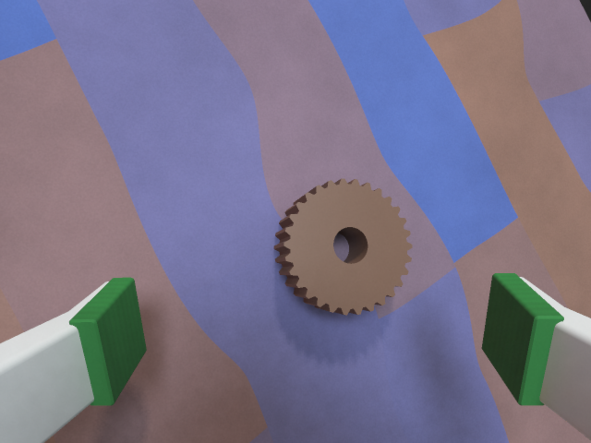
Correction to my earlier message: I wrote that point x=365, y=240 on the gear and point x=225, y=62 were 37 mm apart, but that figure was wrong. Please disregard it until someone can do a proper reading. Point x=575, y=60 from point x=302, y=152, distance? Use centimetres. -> My estimate is 16.5 centimetres.
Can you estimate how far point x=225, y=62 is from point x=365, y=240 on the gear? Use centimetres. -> approx 9.3 centimetres
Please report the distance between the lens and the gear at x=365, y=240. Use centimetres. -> Looks like 15.2 centimetres.
